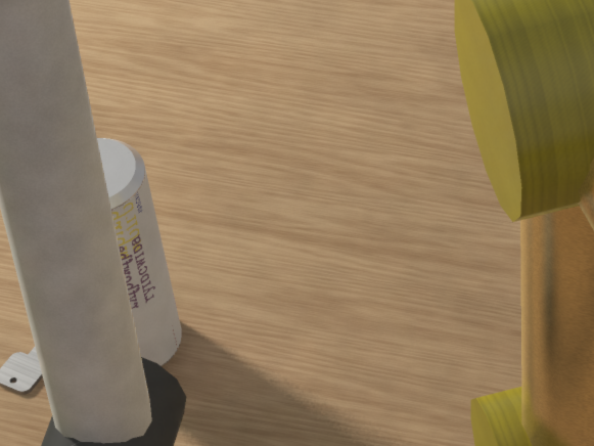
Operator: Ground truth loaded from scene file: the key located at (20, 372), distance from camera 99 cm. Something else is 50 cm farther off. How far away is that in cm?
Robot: That would be 149 cm.
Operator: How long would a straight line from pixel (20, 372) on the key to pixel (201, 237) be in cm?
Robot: 10.3 cm
